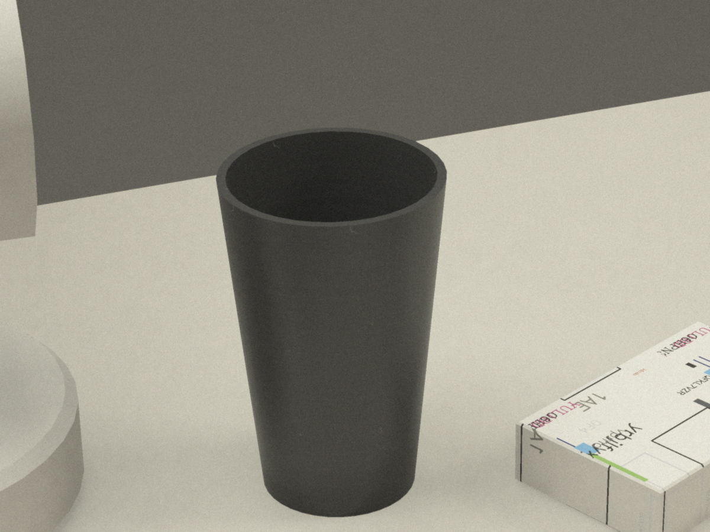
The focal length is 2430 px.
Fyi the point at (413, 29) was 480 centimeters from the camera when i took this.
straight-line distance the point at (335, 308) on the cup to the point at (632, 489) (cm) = 15
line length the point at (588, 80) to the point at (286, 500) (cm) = 355.4
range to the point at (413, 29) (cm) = 480
